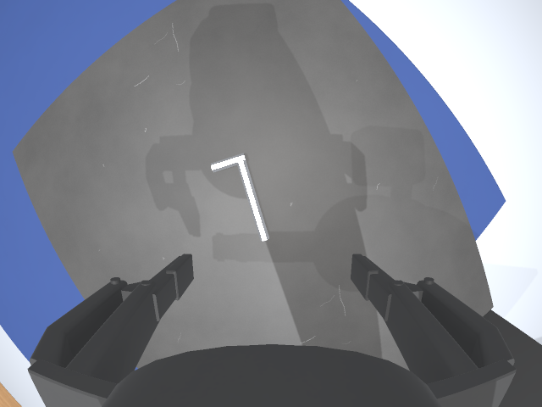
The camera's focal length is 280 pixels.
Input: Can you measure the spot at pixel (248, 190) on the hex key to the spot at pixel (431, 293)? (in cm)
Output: ~12 cm
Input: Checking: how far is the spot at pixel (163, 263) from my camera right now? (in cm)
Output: Somewhere near 19 cm.
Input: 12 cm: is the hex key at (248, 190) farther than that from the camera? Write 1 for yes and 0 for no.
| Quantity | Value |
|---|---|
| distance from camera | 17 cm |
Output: 1
